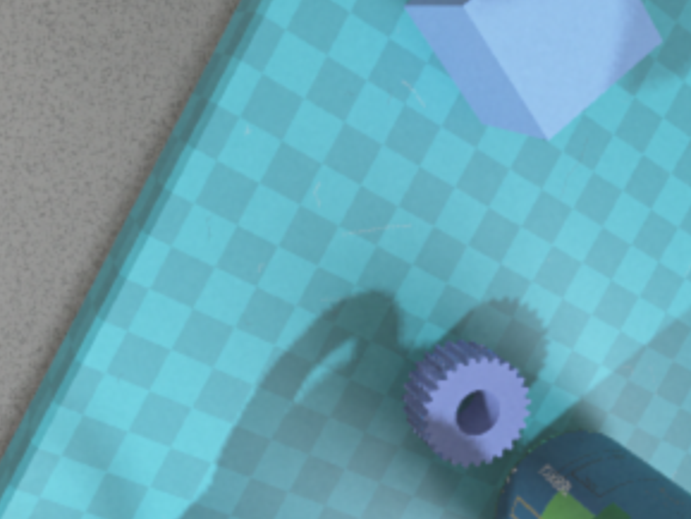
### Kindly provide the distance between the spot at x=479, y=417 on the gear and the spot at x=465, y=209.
6.2 cm

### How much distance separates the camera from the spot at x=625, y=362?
32.4 cm

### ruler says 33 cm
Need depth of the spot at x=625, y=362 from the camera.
33 cm

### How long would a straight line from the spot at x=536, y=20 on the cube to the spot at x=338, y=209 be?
7.6 cm

